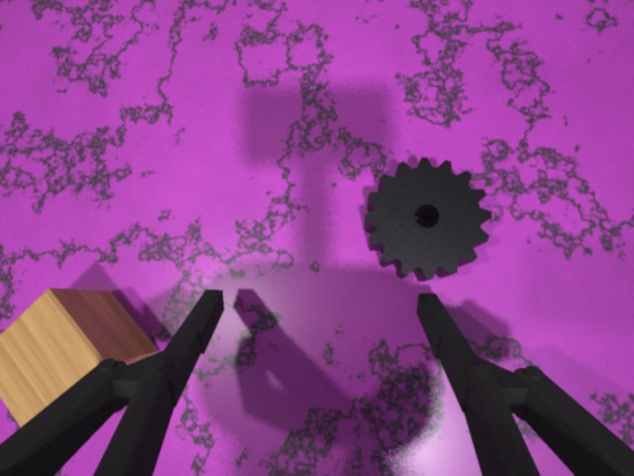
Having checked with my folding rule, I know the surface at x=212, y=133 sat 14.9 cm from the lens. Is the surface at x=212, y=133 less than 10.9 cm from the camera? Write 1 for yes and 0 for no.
0
